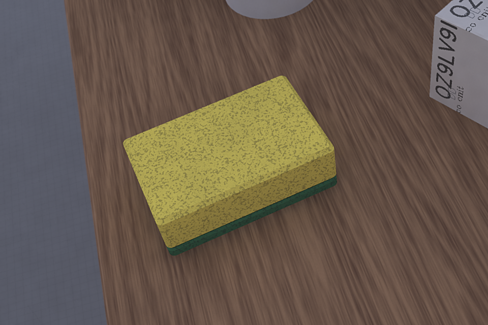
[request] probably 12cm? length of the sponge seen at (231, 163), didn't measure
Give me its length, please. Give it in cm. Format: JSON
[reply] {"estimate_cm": 8.6}
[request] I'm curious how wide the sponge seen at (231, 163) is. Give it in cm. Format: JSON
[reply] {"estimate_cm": 6.1}
